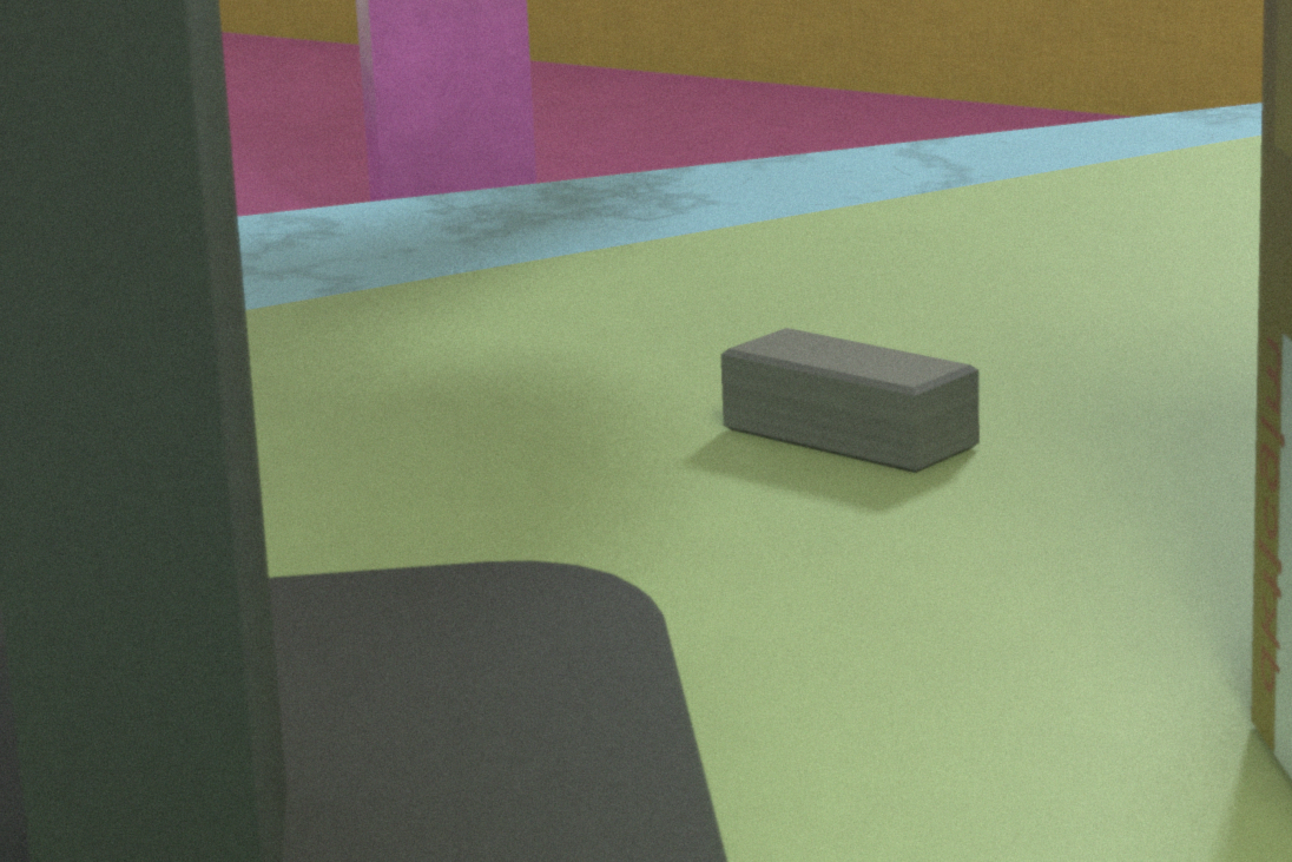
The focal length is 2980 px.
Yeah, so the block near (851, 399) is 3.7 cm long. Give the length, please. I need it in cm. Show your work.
Actual size = 3.7 cm, as given
So the length is 3.7 cm.
